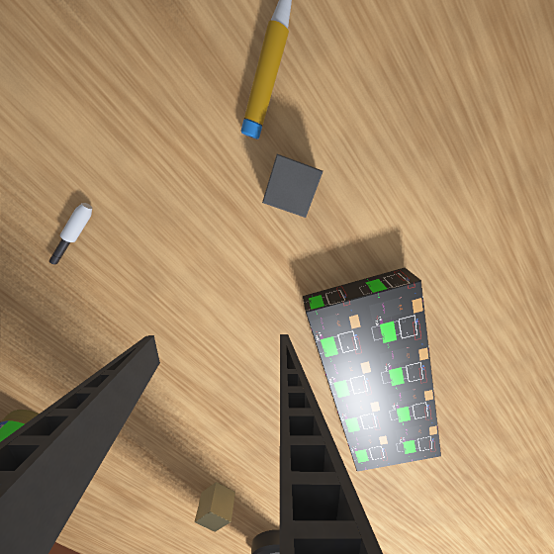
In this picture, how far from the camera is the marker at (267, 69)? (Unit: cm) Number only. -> 16
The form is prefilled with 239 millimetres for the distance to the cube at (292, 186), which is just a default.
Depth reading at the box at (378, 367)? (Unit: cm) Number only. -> 23.1
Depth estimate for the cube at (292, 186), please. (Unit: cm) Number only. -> 16.9
